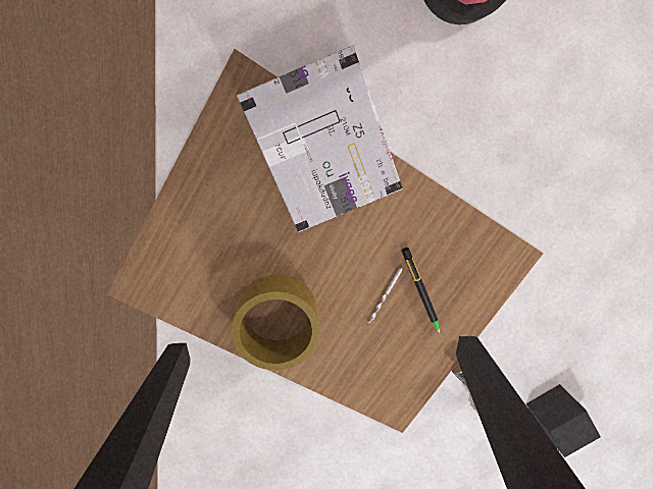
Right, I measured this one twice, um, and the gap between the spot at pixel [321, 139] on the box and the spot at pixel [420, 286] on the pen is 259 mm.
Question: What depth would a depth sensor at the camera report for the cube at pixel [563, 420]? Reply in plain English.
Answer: The camera is 612 mm from the cube at pixel [563, 420].

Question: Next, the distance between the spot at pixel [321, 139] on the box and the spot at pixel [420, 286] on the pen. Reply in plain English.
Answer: It's 259 mm.

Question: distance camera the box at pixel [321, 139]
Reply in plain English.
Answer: Depth: 451 mm.

